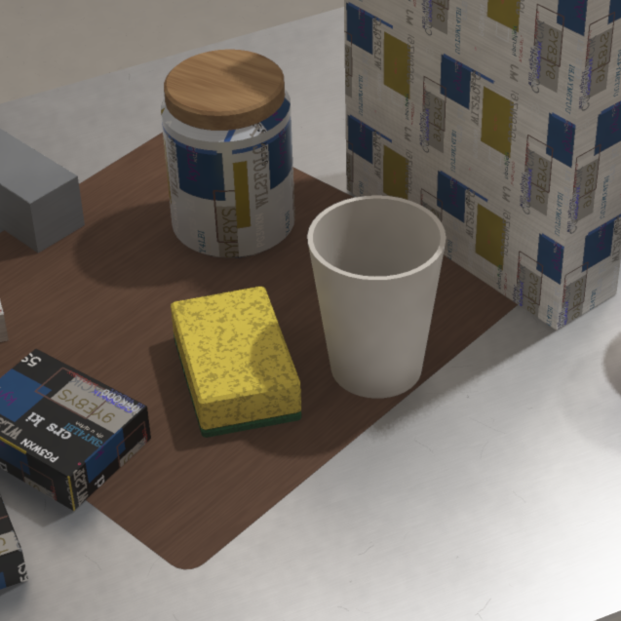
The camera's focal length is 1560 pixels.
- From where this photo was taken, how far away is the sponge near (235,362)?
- The camera is separated from the sponge near (235,362) by 944 mm.
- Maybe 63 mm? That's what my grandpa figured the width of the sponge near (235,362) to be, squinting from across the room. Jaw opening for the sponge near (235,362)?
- The true width of the sponge near (235,362) is 64 mm.
